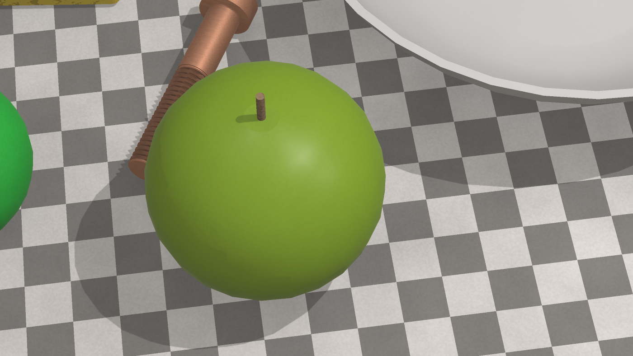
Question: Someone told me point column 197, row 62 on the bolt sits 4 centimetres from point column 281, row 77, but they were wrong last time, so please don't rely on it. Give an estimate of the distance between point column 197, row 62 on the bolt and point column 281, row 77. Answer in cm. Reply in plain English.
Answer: I get 7 centimetres.

